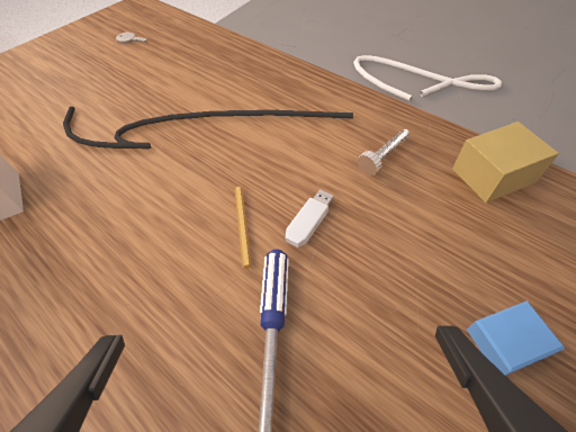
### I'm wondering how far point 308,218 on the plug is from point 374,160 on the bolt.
It comes to 2.8 inches.

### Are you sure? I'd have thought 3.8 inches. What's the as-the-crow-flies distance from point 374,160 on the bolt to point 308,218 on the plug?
Just about 2.8 inches.

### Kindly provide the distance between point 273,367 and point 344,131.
The distance is about 8.4 inches.

